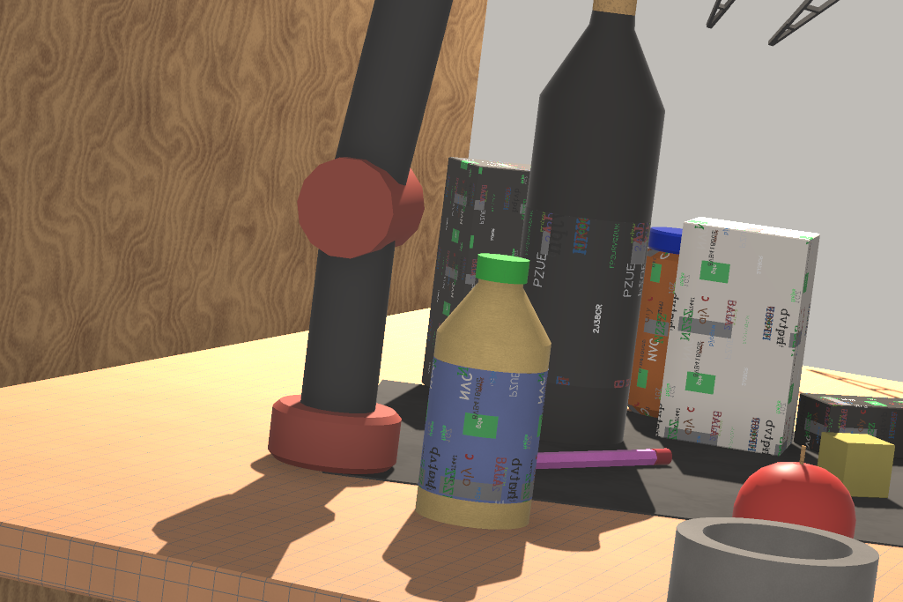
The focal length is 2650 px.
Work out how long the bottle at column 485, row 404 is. about 15 centimeters
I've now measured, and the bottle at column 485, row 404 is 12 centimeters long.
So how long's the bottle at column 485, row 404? 12 centimeters
